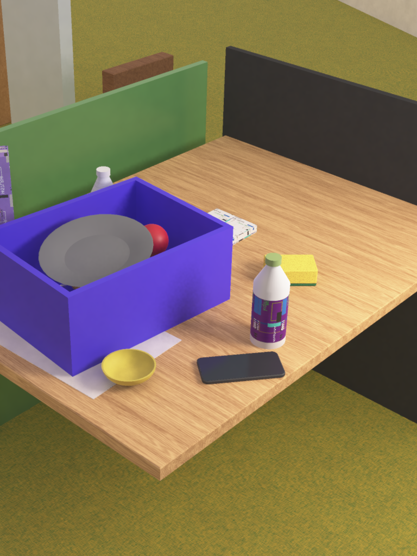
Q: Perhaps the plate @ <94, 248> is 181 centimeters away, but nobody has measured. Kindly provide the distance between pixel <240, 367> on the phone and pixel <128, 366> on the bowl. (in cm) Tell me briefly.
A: Looks like 20 centimeters.
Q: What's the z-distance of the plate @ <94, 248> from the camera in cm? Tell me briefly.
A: Somewhere near 185 centimeters.
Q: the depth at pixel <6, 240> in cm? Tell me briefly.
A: Roughly 184 centimeters from the viewpoint.
